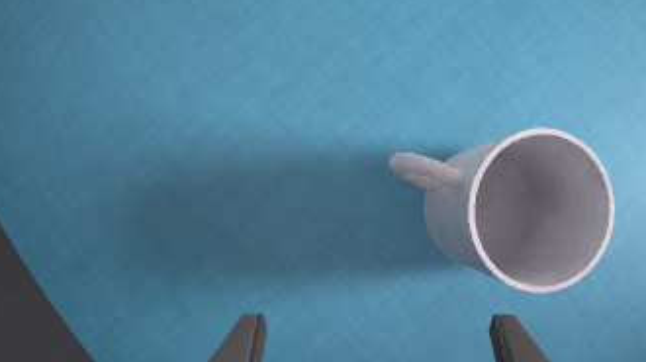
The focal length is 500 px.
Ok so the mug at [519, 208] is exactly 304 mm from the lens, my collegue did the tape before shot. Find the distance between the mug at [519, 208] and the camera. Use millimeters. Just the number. 304
